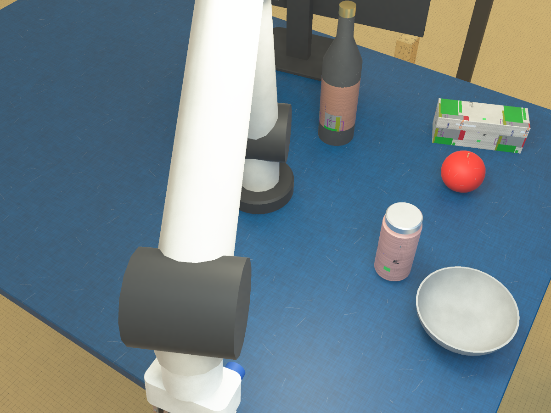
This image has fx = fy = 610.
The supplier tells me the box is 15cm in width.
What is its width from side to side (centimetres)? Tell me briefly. For the box, the width is 15cm.
